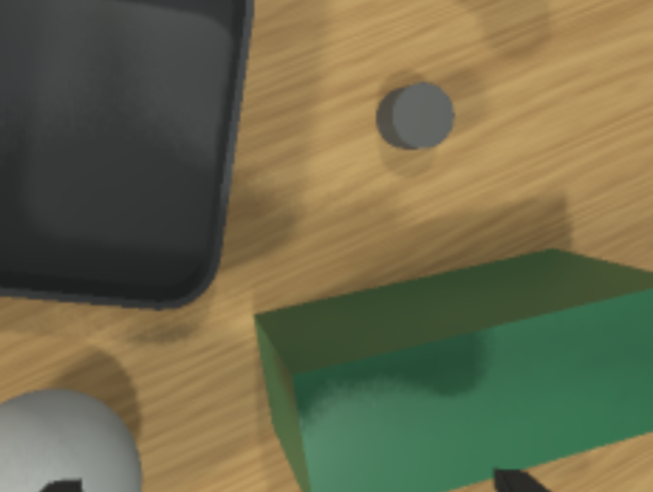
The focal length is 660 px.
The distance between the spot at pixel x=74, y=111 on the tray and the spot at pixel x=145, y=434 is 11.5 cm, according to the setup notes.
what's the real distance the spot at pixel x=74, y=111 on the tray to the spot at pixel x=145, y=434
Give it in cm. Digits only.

11.5

